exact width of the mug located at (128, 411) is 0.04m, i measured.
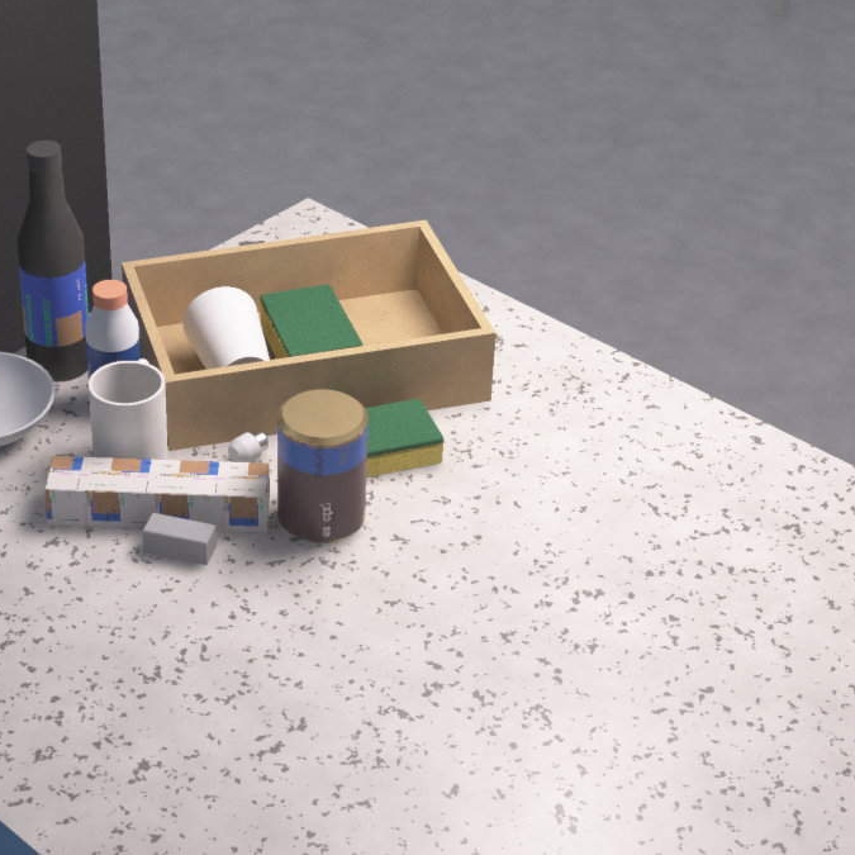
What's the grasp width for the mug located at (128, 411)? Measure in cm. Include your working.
Real span = 4.0 cm, as given
Answer: 4.0 cm
